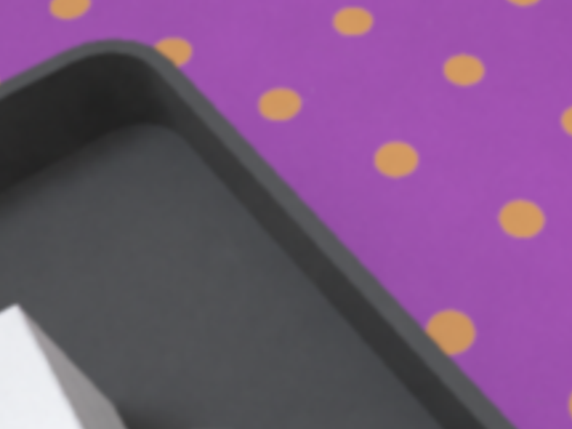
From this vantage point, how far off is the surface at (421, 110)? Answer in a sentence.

That's 200 mm.

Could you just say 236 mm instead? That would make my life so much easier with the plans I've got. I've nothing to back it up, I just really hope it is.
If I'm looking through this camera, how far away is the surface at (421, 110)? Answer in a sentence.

That's 200 mm.

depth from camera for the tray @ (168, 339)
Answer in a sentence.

It's about 170 mm away.

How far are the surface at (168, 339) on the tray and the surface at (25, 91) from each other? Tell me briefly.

About 61 mm apart.

